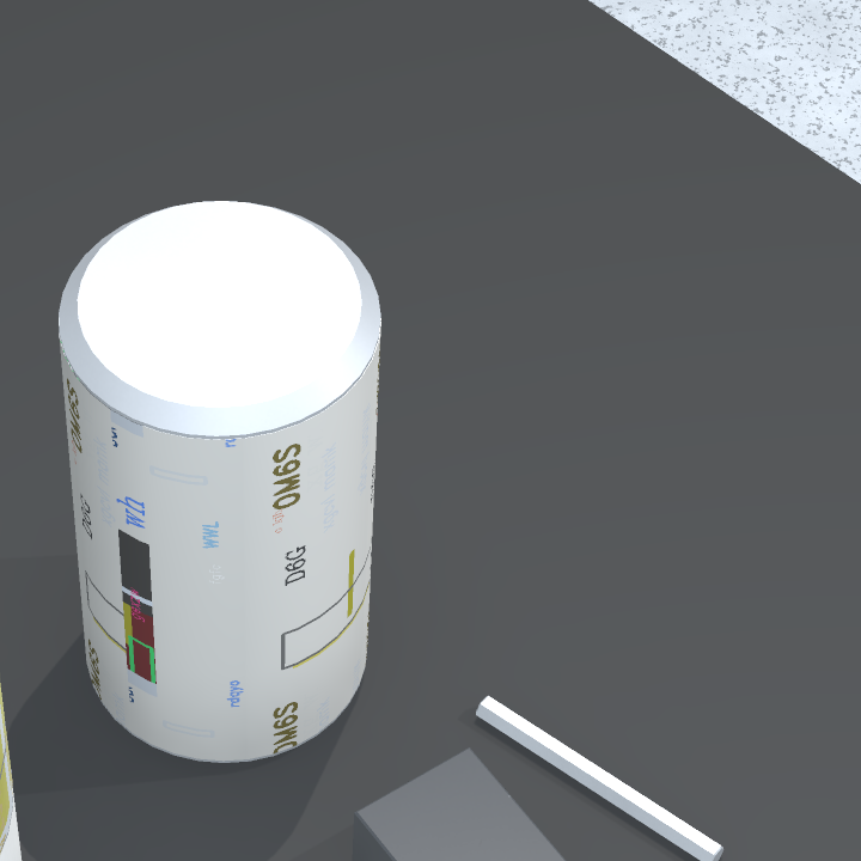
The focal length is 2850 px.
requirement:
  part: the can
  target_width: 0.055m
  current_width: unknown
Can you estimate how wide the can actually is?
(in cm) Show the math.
Depth ≈ 60.2 cm
Endpoints: (72, 481), (373, 481)
Size in the image = 373 − 72 = 301 px
Actual size = depth × size in the image ÷ focal length = 60.2 × 301 ÷ 2850 = 6.4 cm
